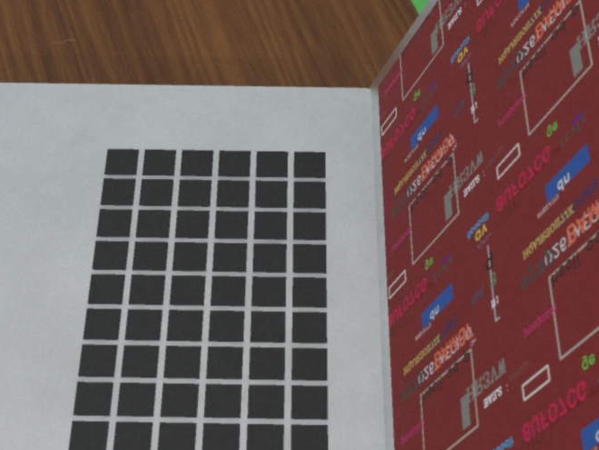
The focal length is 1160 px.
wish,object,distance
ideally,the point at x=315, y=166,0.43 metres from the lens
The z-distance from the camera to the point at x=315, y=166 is 0.587 metres.
